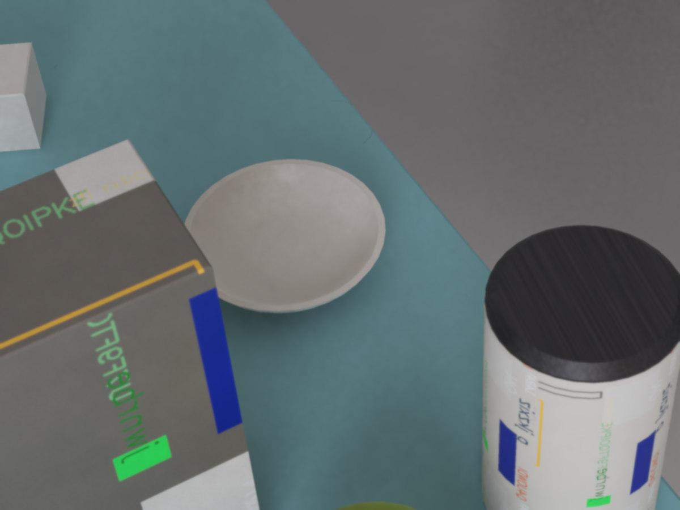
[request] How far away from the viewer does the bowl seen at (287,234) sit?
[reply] 67.8 cm
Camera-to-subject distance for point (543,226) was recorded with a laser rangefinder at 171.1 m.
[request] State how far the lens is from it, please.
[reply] That 171.1 m doesn't fit this picture. I'd estimate 171.1 cm.
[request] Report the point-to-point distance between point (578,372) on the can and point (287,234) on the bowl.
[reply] 23 cm
